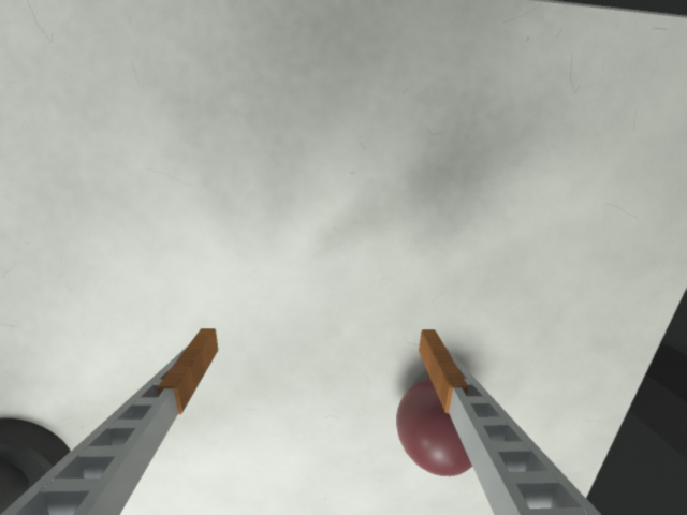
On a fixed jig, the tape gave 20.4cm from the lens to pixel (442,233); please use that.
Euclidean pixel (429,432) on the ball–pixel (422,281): 9.8cm
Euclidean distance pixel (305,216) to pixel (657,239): 24.6cm
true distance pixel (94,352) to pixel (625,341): 40.9cm
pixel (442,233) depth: 20.4cm
